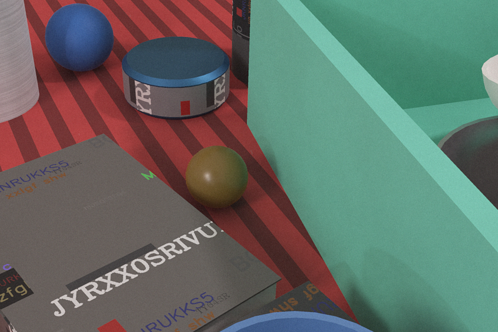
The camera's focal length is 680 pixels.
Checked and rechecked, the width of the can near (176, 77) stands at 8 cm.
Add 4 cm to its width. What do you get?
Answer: It works out to 12 cm.
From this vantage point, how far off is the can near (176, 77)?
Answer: Depth: 50 cm.
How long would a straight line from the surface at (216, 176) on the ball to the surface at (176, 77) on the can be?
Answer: I get 12 cm.
